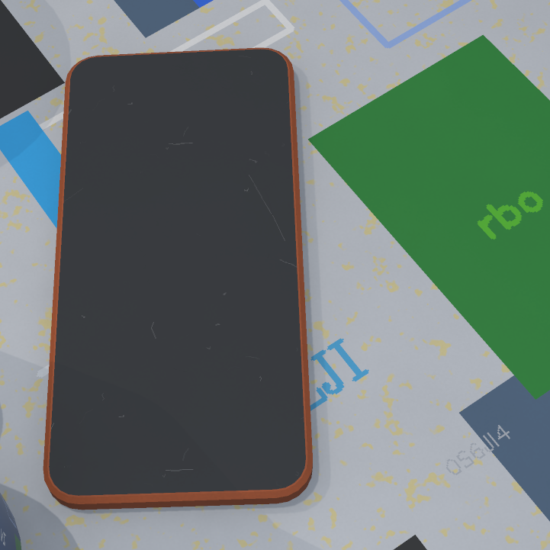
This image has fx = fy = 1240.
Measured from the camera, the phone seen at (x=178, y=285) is 379 mm away.
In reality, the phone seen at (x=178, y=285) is 76 mm wide.
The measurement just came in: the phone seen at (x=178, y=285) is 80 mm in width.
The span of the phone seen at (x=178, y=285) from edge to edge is 80 mm.
